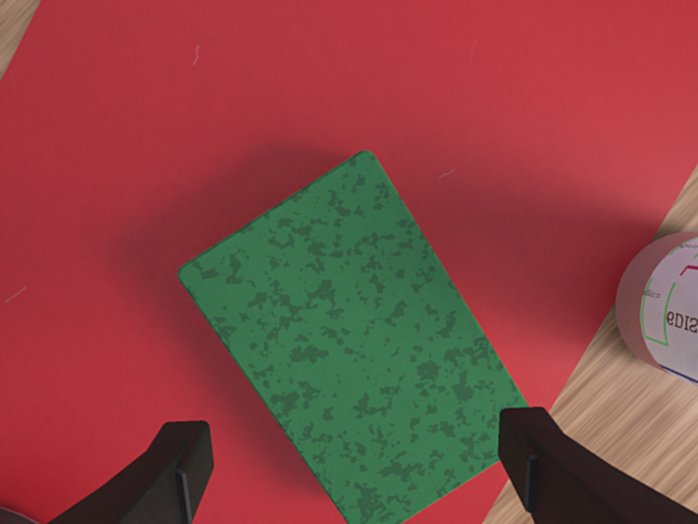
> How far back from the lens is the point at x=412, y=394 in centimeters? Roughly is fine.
Roughly 16 centimetres from the viewpoint.
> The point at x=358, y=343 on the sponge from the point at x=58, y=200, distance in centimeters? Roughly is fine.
About 12 centimetres, straight-line.
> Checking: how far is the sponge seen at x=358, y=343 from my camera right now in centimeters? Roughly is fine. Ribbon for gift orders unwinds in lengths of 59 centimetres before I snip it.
16 centimetres or so.
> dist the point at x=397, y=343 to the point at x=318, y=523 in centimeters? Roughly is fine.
It comes to 9 centimetres.
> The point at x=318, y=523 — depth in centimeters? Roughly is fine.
That's 19 centimetres.
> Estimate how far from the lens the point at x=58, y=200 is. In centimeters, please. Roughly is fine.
The point at x=58, y=200 sits about 17 centimetres away.
